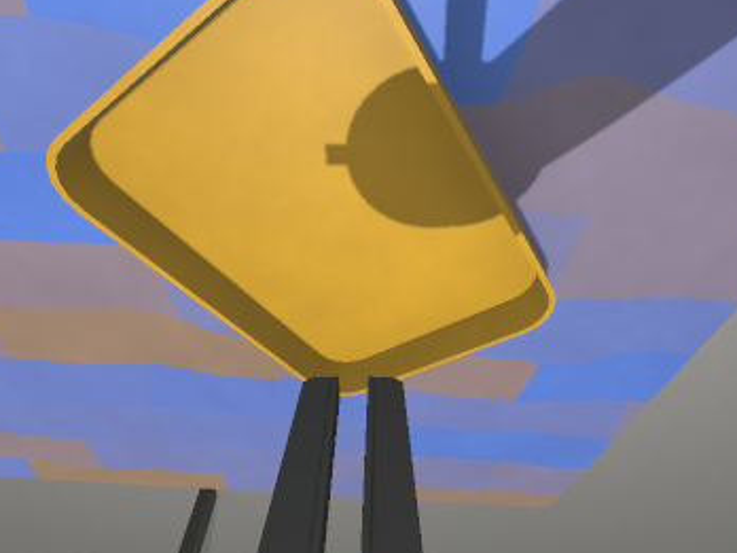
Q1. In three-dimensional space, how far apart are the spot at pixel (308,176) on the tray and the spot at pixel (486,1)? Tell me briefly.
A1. About 108 millimetres apart.

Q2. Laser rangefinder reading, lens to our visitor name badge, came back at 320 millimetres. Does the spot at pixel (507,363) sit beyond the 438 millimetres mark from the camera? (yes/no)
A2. no

